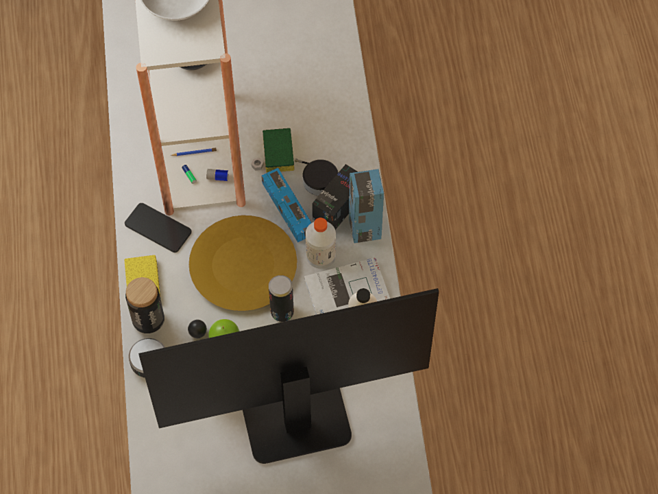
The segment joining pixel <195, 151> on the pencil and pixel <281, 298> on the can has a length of 0.5 meters.
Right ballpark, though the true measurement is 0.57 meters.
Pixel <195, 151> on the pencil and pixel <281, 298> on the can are 0.57 meters apart.
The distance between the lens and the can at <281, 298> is 3.7 meters.
